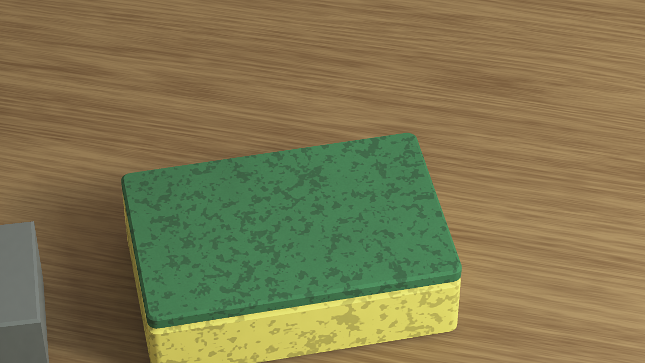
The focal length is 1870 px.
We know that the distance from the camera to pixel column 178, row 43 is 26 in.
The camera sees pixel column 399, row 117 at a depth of 25 in.
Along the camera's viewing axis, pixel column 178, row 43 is 26 in out.
